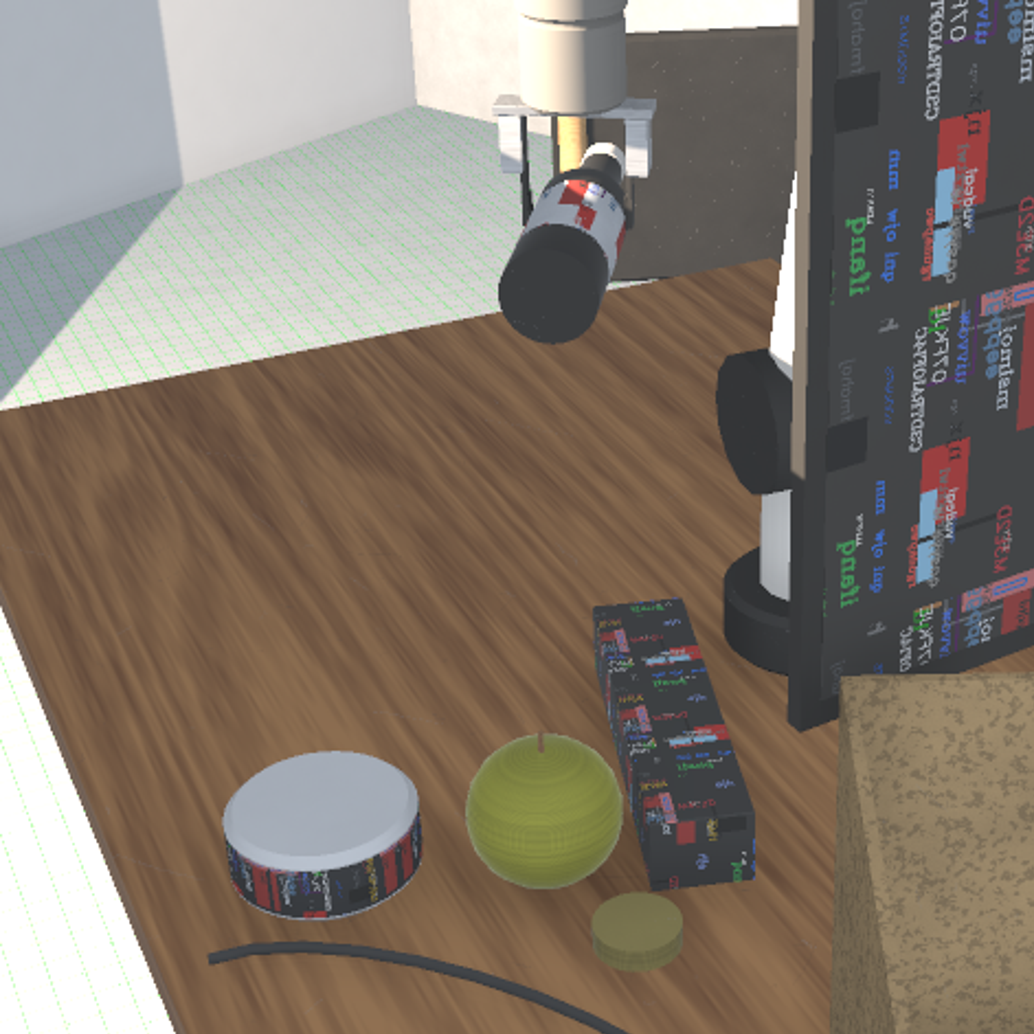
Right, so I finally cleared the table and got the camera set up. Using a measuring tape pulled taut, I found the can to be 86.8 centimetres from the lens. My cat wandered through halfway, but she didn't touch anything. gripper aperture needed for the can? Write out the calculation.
Distance ≈ 86.8 cm (as stated)
Endpoints: (227, 846), (420, 825)
Size in pixels = √((420 − 227)² + (846 − 825)²) = 194 px
Focal length ≈ 2010 px
True size = distance × size in pixels ÷ focal length = 86.8 × 194 ÷ 2010 = 8.4 cm
